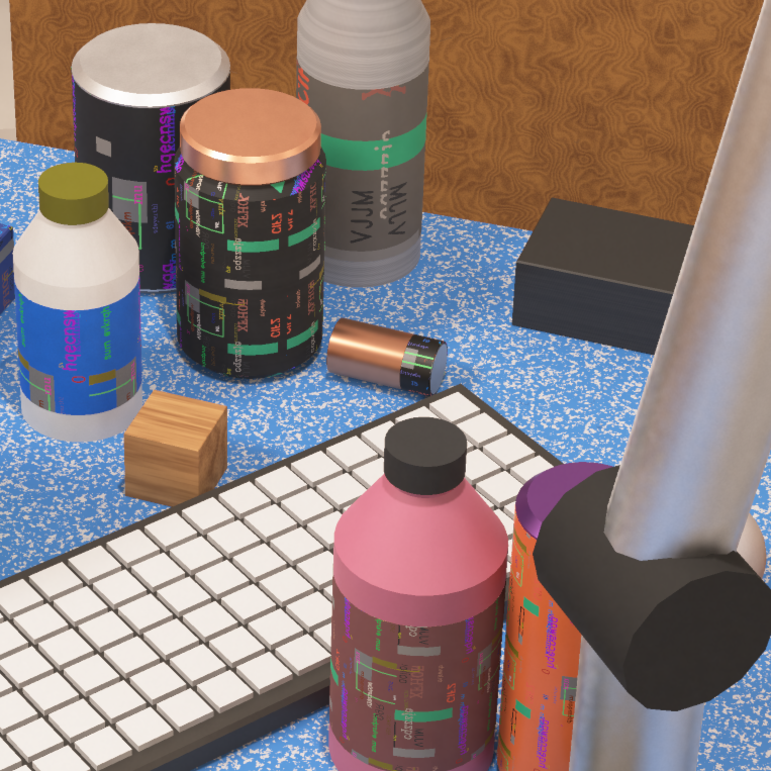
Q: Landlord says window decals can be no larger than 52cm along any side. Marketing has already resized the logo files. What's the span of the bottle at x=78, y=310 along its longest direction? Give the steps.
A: Distance from the camera ~ 128.8 cm
Edges: (73, 162), (81, 441)
Apparent span = sqrt((81 - 73)**2 + (441 - 162)**2) = 279 px
Focal length ~ 2940 px
Real span = distance from the camera * apparent span / focal length = 128.8 * 279 / 2940 = 12.2 cm
